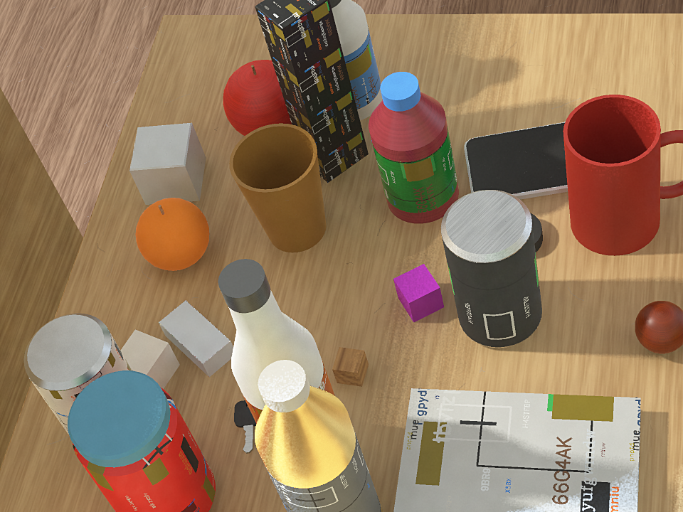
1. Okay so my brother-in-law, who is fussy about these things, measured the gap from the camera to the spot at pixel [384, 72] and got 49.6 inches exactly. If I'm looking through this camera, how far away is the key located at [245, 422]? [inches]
41.7 inches
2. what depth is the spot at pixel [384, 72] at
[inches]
49.6 inches
